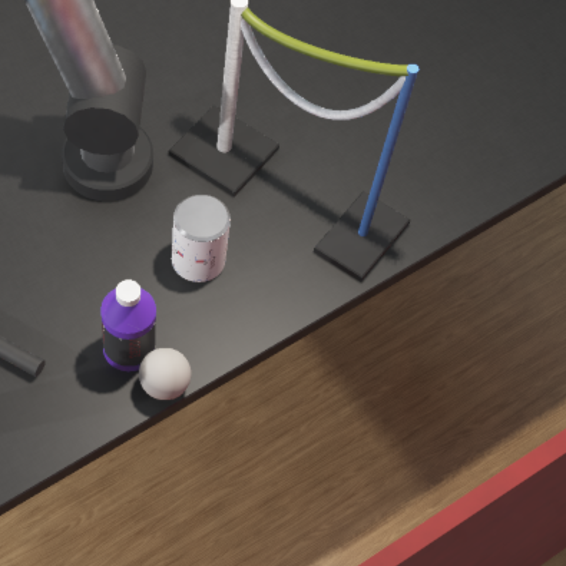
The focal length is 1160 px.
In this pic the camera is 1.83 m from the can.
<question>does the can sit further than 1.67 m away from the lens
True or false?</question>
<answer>true</answer>
